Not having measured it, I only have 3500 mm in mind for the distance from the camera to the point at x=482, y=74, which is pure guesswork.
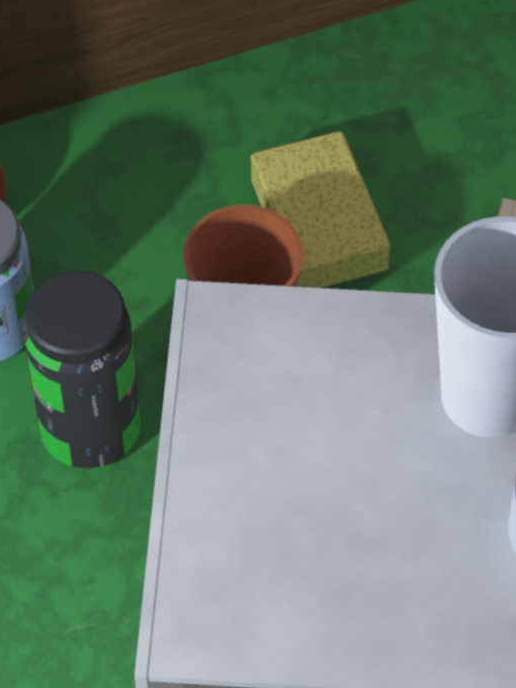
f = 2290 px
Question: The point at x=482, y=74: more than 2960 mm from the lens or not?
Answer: no

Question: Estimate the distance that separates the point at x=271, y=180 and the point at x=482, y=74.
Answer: Roughly 203 mm.

